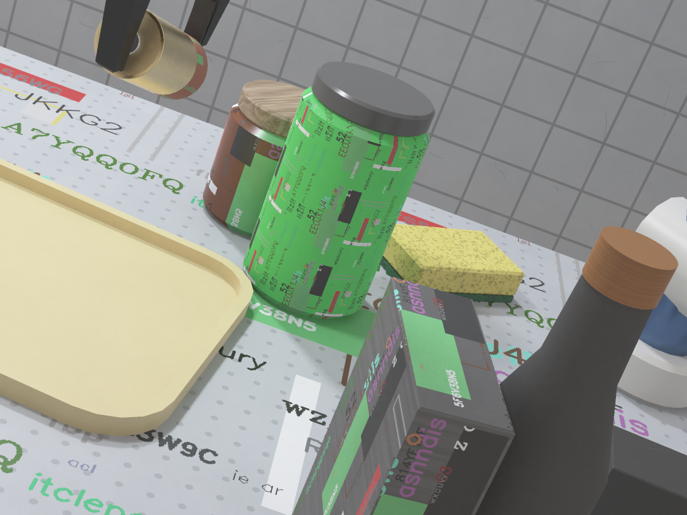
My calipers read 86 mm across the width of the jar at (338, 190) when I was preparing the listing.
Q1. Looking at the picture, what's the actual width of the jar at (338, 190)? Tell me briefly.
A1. According to the information above, 86 mm.

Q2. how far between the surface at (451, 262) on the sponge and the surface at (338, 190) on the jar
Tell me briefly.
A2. I get 167 mm.

